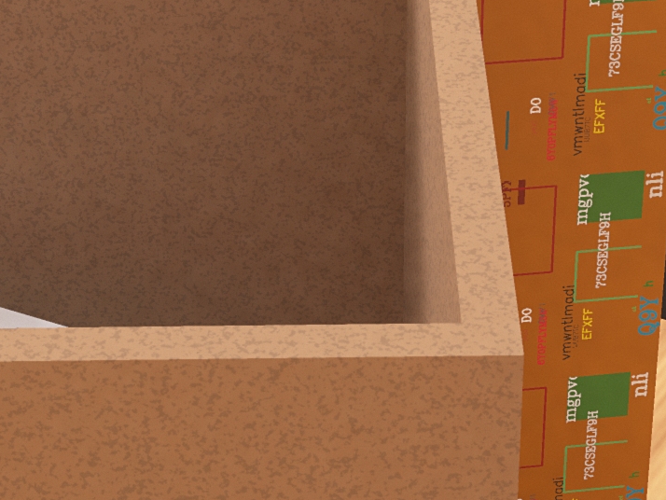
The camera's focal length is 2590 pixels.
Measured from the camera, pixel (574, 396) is 612mm away.
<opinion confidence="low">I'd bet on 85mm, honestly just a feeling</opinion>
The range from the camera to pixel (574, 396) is 612mm.
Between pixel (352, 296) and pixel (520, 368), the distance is 223mm.
